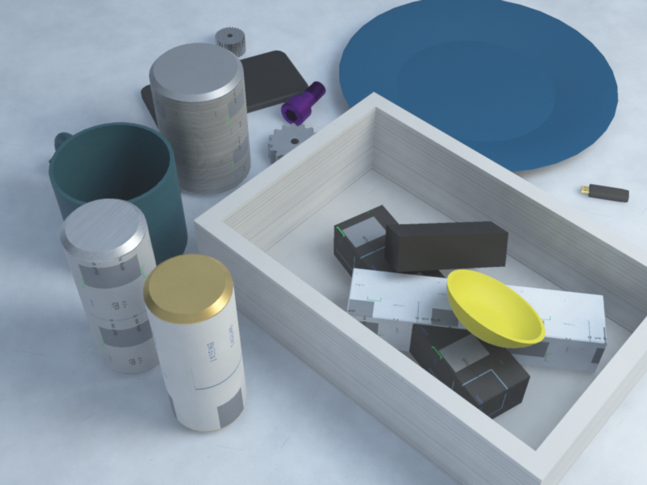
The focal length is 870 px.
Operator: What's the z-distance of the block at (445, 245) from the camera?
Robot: 630mm
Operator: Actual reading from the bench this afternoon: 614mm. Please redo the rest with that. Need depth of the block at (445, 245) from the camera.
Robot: 614mm
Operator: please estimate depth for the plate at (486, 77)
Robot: 835mm
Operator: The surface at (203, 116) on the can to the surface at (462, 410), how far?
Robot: 302mm
